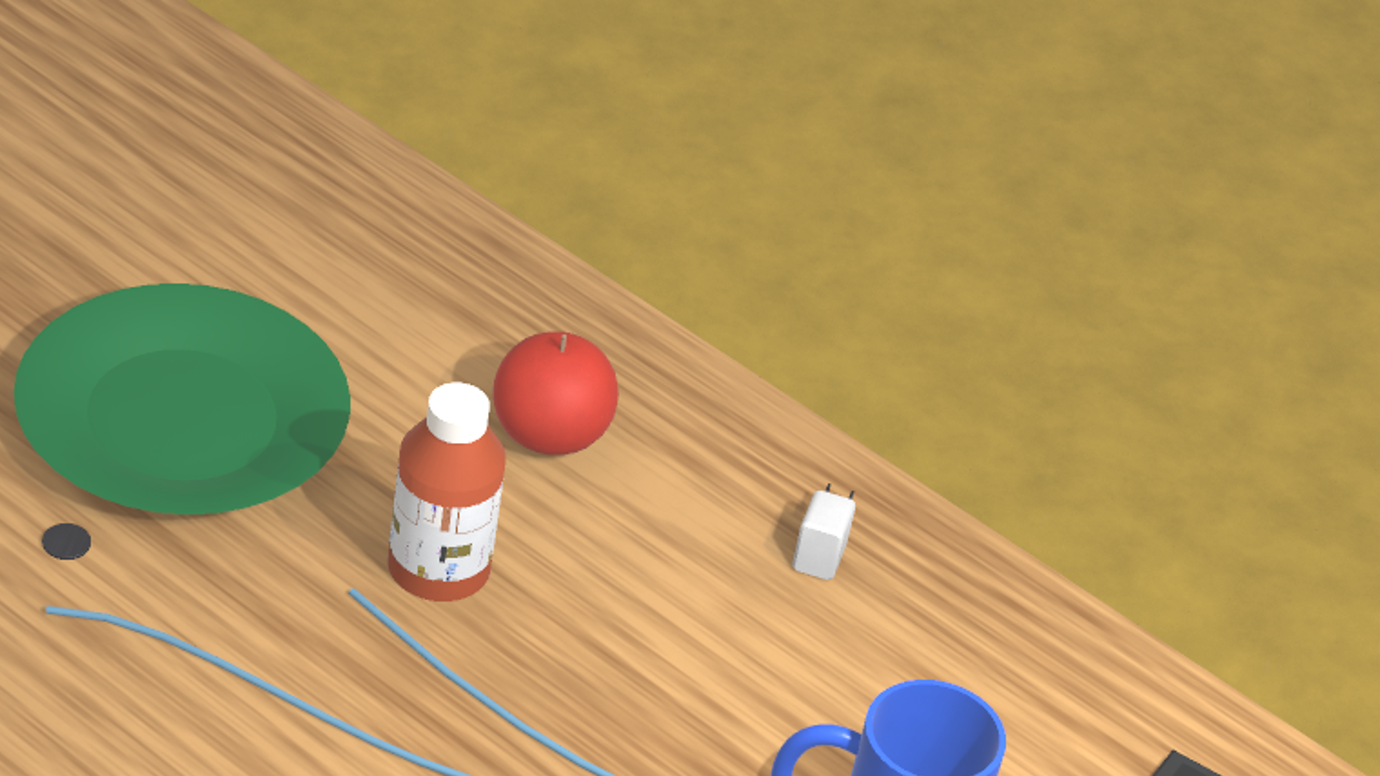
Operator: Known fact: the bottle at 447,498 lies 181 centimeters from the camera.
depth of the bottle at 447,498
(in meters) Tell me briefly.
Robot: That's 1.81 metres.
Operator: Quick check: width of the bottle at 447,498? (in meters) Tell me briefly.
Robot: 0.05 metres
